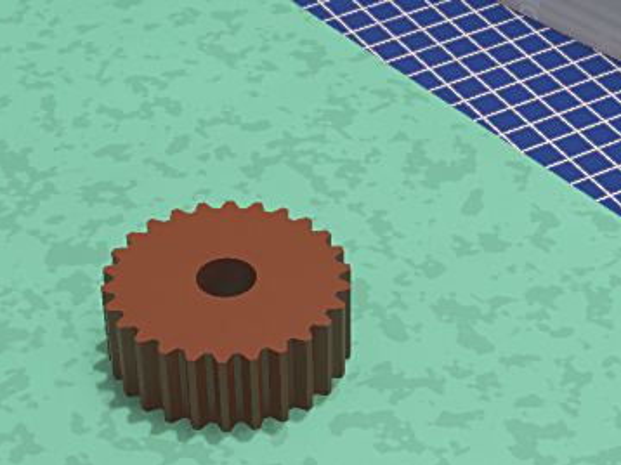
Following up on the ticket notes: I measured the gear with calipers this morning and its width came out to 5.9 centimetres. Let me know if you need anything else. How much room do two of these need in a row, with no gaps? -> It works out to 11.8 centimetres.
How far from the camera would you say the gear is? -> The depth is 43.7 centimetres.
